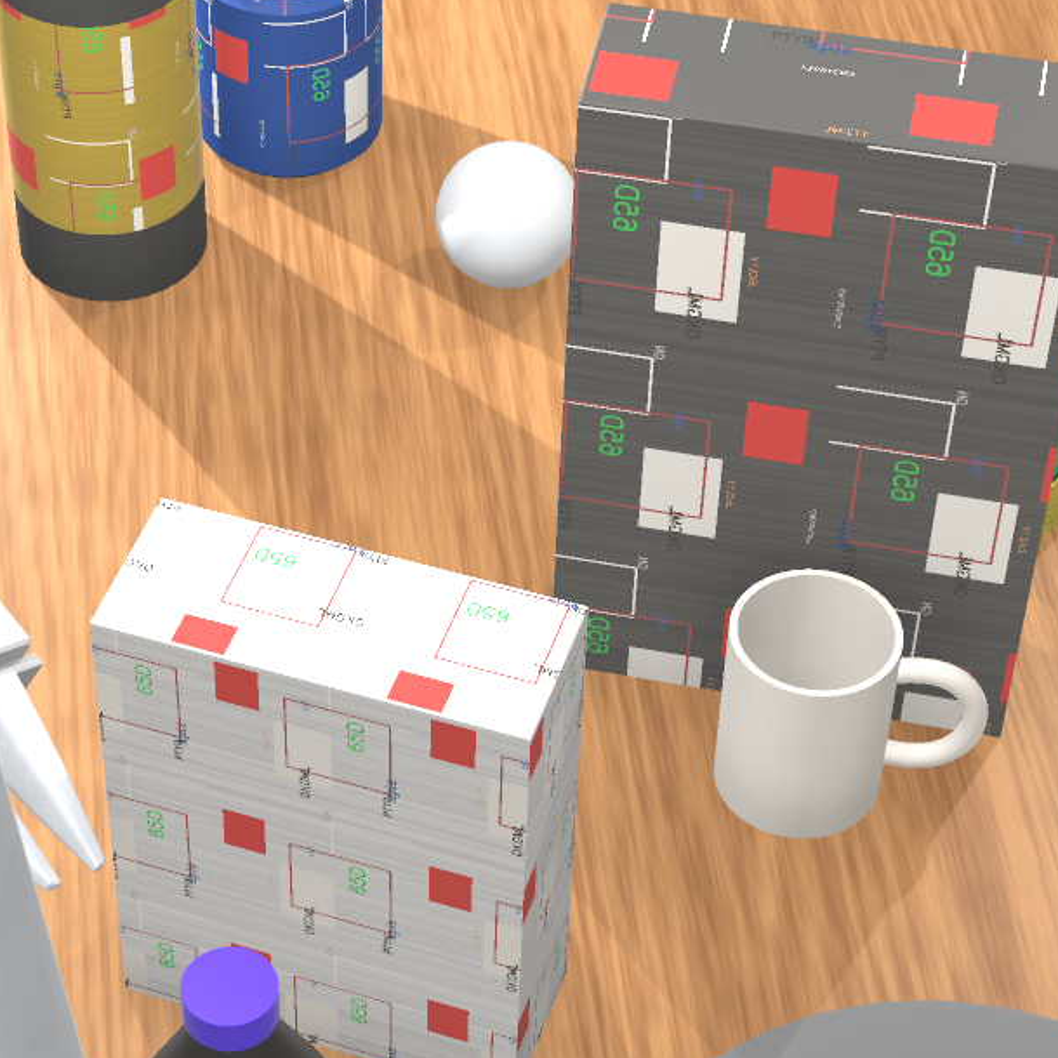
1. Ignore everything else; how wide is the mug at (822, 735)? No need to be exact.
roughly 9cm
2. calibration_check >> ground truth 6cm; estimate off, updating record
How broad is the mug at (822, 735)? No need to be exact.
6cm
